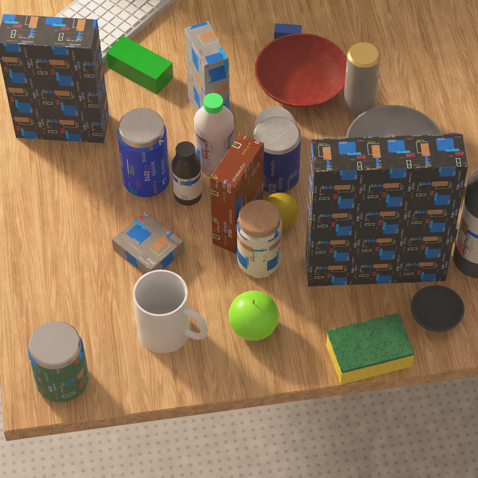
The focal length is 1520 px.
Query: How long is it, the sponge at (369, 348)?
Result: 0.12 meters
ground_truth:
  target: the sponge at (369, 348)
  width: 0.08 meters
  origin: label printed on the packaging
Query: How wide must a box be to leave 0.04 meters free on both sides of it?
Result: 0.16 meters
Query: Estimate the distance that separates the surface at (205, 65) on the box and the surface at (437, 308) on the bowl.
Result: 0.51 meters
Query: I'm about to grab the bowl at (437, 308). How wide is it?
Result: 0.08 meters
